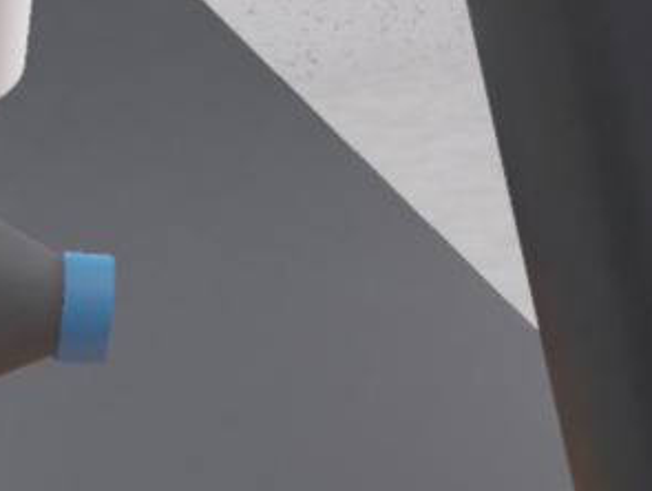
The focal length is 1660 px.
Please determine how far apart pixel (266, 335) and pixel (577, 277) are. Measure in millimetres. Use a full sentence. A straight line from pixel (266, 335) to pixel (577, 277) would be 617 millimeters long.
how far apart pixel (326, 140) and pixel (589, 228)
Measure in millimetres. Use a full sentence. From pixel (326, 140) to pixel (589, 228) it is 896 millimeters.
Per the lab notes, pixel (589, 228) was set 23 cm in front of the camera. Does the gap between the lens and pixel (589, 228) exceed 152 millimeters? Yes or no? yes
